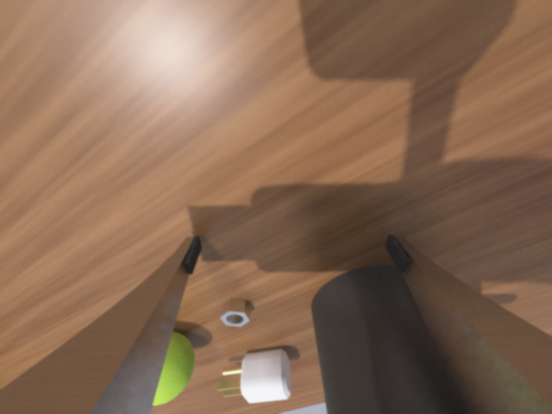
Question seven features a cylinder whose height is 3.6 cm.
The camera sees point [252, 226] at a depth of 11.7 cm.
